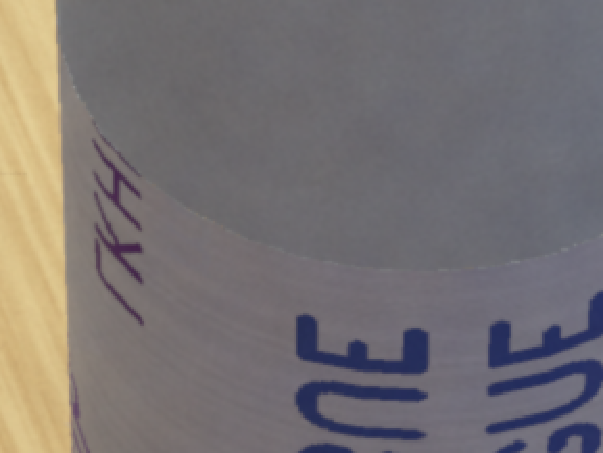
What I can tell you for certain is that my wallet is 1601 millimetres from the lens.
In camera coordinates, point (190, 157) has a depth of 682 millimetres.
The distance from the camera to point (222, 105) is 673 millimetres.
